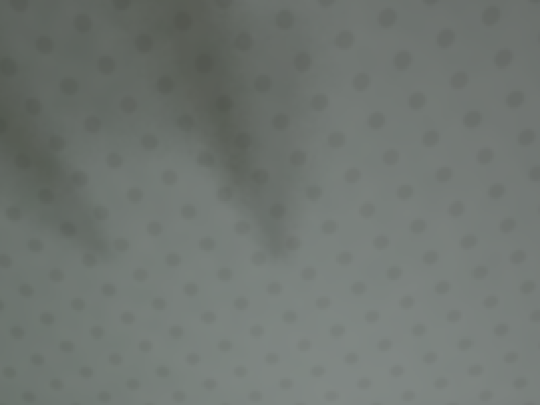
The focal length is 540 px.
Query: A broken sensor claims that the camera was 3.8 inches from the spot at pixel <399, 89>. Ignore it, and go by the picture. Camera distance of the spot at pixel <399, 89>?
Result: roughly 6.5 inches
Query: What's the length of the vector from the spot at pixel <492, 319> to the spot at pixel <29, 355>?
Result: roughly 6.4 inches
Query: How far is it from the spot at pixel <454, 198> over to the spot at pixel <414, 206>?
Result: roughly 0.5 inches
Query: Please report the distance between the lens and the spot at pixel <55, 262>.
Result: roughly 6.8 inches
